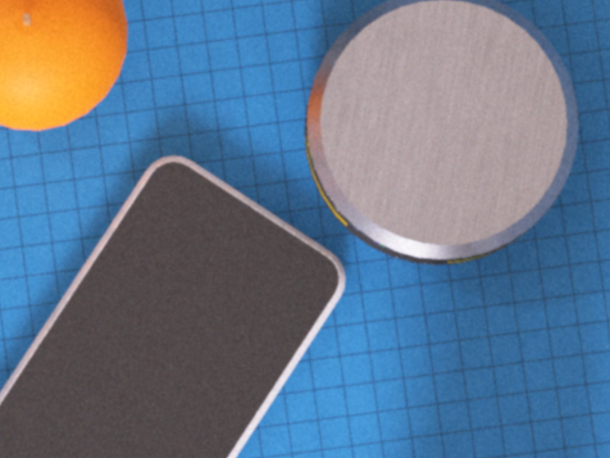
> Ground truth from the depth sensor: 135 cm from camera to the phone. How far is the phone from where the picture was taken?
Relative to the camera, the phone sits at a depth of 135 cm.
